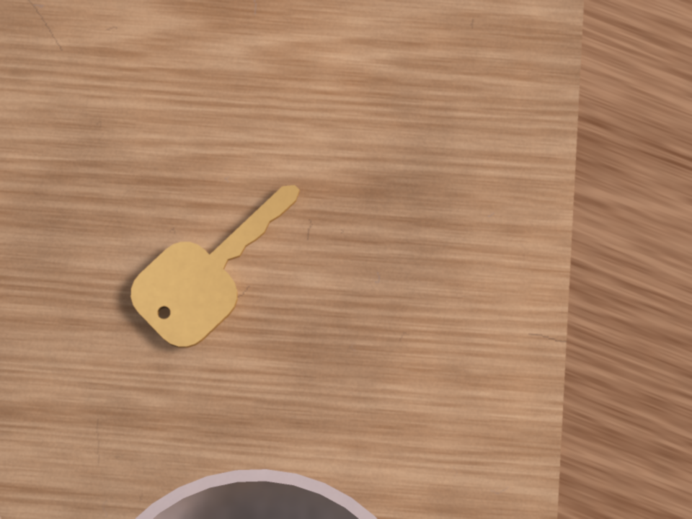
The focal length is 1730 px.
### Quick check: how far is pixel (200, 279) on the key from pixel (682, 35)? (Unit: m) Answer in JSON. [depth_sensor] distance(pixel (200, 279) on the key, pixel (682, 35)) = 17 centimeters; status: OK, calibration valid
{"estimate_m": 0.17}

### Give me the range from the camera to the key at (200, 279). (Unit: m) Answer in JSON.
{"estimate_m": 0.527}

